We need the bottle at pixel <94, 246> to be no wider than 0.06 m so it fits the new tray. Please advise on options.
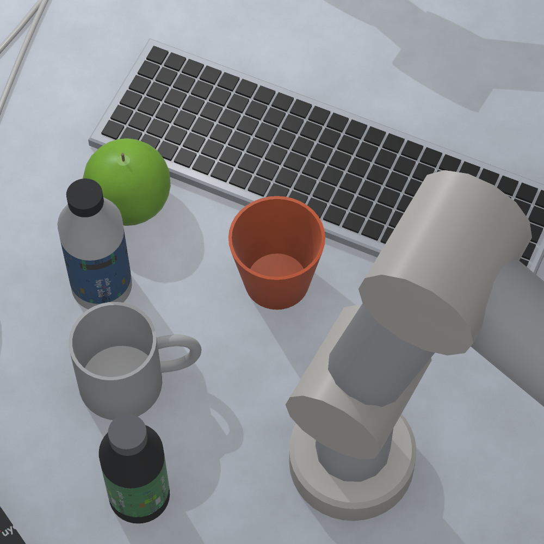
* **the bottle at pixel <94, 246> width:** 0.05 m
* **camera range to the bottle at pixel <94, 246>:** 1.45 m
